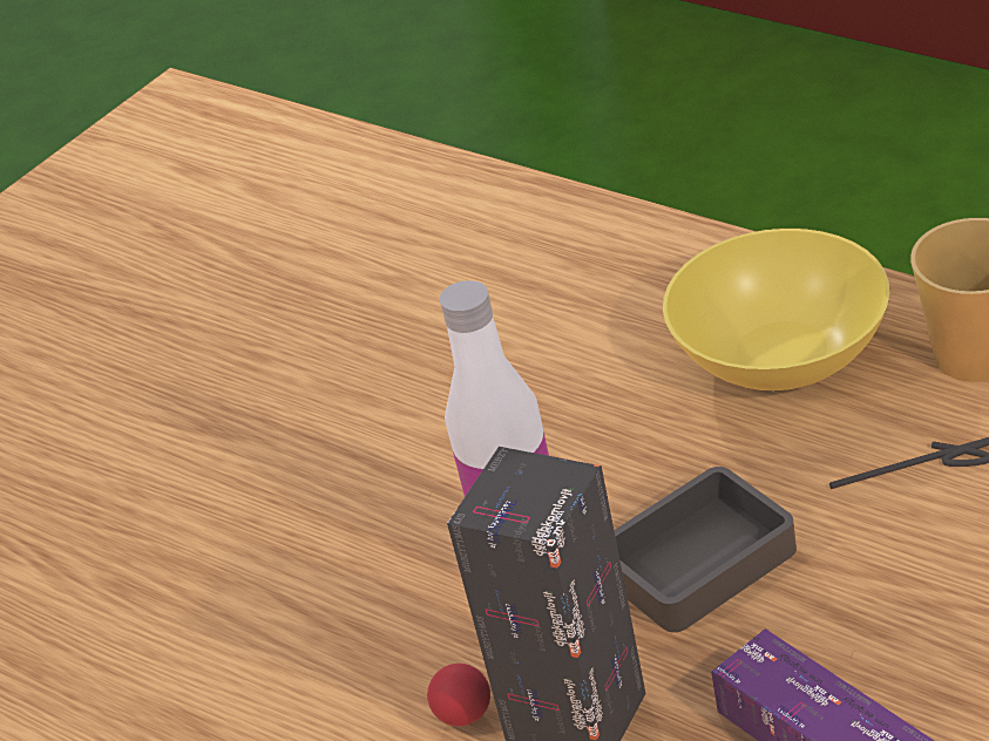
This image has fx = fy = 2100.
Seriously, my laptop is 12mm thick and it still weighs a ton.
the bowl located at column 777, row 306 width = 163mm.
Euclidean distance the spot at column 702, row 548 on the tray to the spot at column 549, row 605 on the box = 244mm.
